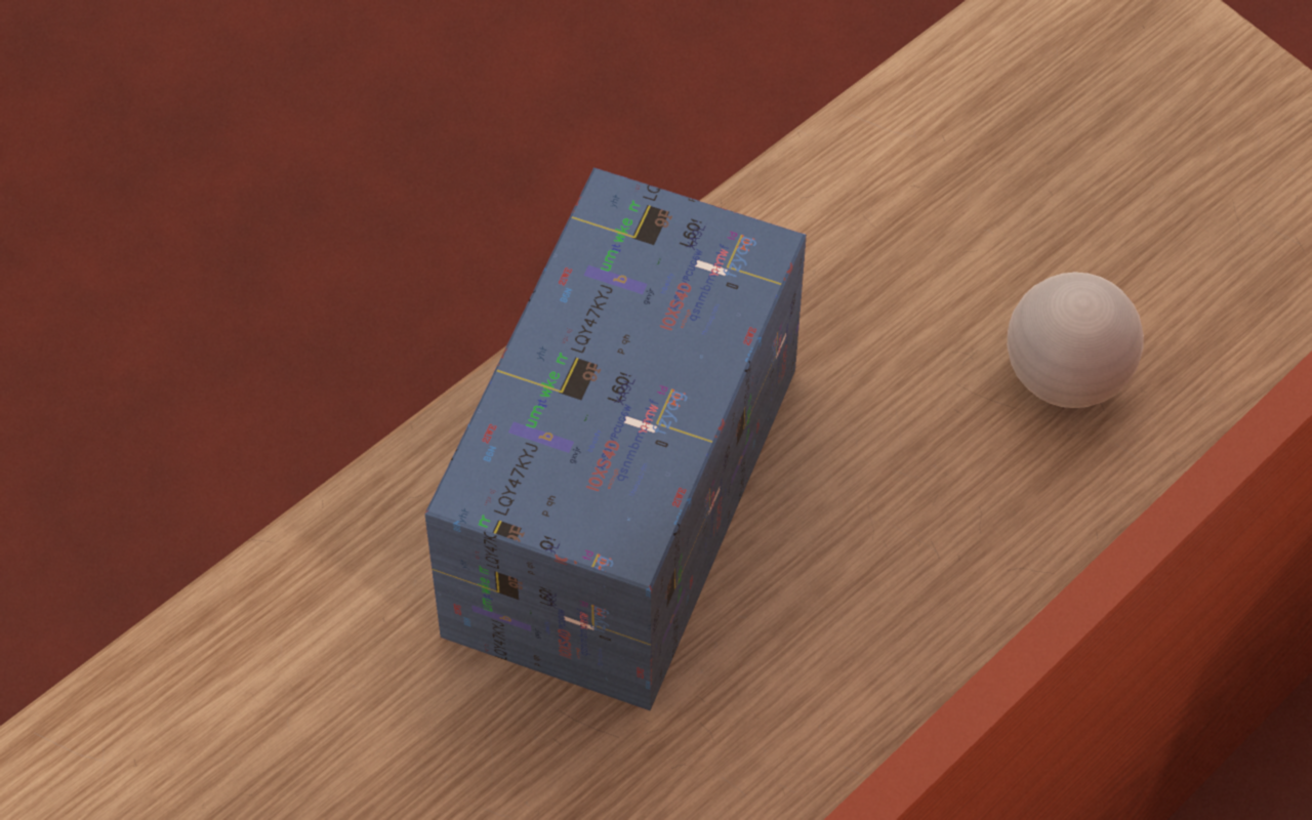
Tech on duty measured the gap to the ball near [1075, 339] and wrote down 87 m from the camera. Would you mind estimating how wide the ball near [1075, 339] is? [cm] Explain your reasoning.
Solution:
87 m can't be right, so I'll go by the picture.
Distance from the camera ≈ 86.8 cm
Edges: (1027, 387), (1123, 292)
Span in pixels = √((1123 − 1027)² + (387 − 292)²) = 135 px
Focal length ≈ 2990 px
Real span = distance from the camera × span in pixels ÷ focal length = 86.8 × 135 ÷ 2990 = 3.9 cm
